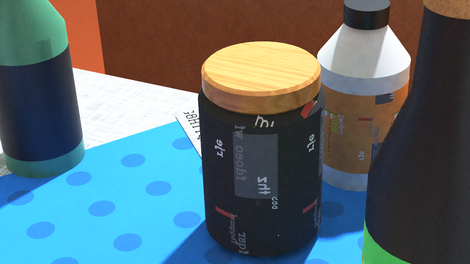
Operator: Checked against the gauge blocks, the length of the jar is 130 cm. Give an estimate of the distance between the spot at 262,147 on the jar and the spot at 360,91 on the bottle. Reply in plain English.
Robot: Somewhere around 100 millimeters.
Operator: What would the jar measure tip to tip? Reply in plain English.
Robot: It looks closer to 134 millimeters, so I'd double-check that 130 cm.
